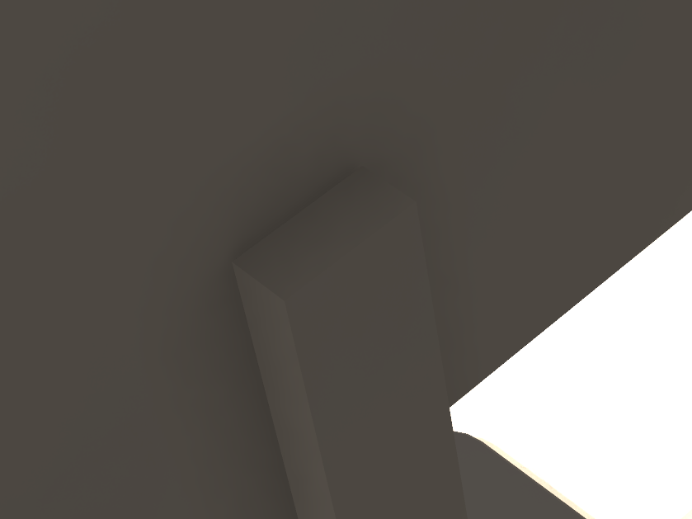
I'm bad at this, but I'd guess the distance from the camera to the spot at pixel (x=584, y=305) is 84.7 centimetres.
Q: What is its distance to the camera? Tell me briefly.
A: The spot at pixel (x=584, y=305) sits about 99.8 centimetres away.
